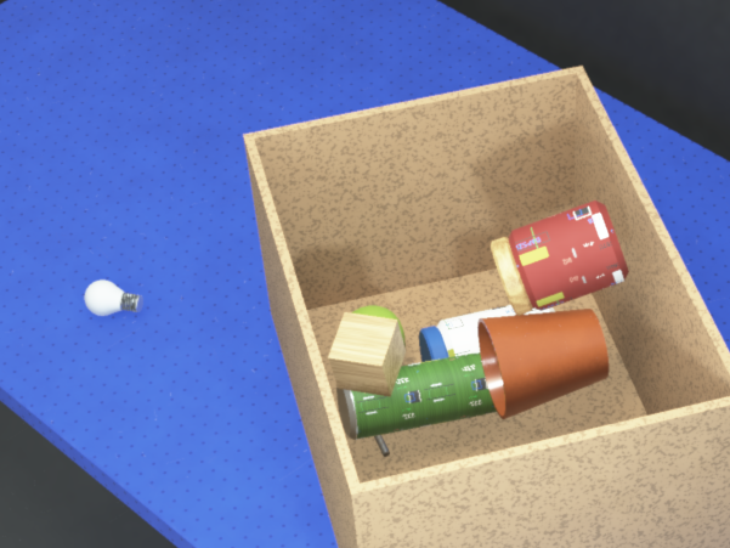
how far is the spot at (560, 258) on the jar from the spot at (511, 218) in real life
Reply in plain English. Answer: It comes to 0.27 m.
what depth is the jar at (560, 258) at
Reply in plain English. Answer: 1.42 m or so.
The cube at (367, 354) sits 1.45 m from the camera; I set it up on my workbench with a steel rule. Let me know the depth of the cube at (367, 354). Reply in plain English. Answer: It's 1.45 m away.
